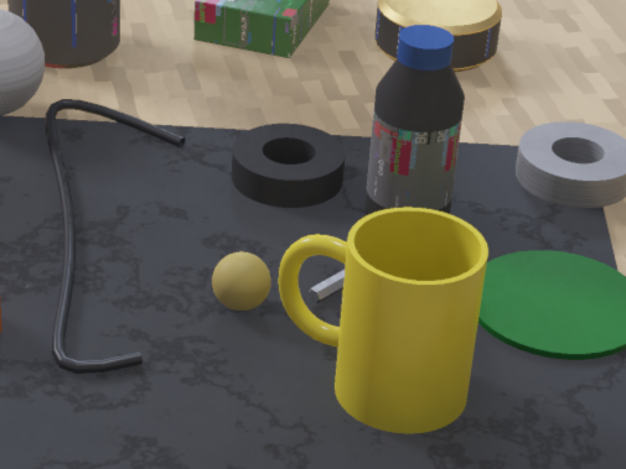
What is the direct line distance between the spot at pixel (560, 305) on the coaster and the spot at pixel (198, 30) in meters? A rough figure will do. 0.37 meters
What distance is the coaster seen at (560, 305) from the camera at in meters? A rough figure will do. 0.92 meters
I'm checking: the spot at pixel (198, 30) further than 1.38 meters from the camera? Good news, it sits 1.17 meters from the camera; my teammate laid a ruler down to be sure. No
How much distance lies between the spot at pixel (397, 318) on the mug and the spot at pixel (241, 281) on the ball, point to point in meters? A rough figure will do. 0.12 meters
